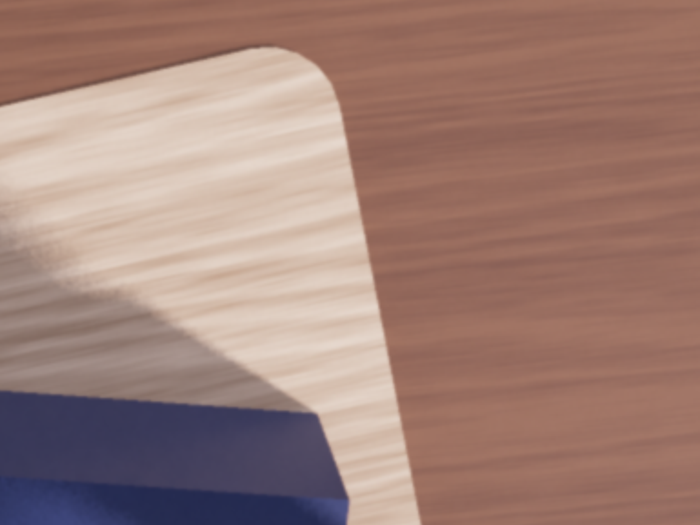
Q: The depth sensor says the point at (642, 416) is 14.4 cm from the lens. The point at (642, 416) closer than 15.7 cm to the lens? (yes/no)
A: yes
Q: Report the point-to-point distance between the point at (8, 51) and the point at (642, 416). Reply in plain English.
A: 11.3 cm
